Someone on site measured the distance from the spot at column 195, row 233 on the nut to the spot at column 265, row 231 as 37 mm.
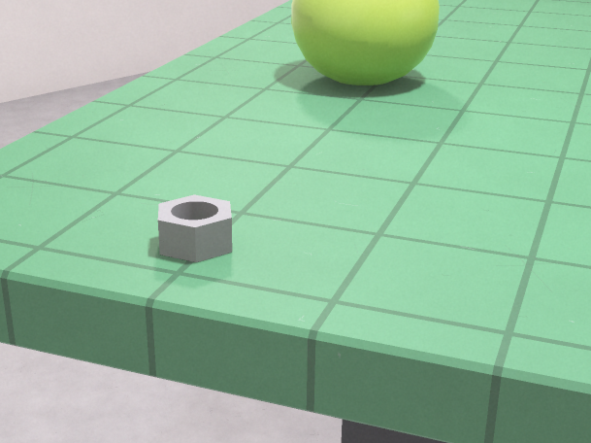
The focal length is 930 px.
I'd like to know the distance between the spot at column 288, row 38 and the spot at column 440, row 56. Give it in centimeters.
10.7 cm.
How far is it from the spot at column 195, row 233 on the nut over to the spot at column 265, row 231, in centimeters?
3.7 cm.
